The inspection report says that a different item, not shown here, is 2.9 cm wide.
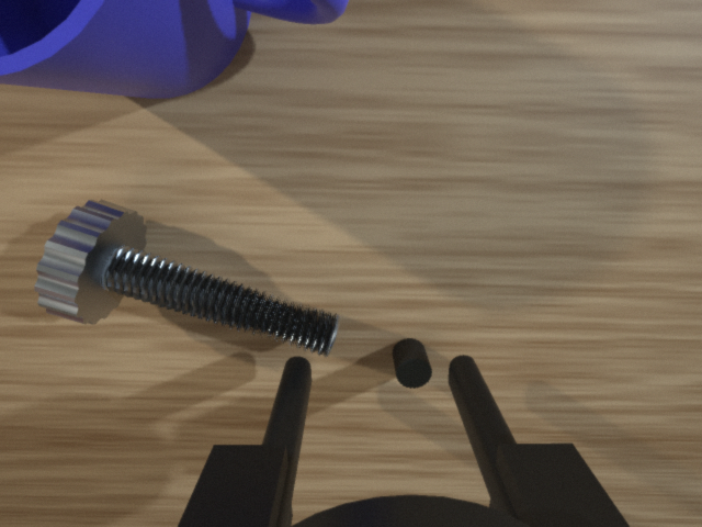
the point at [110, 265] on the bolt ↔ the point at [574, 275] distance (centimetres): 20.1
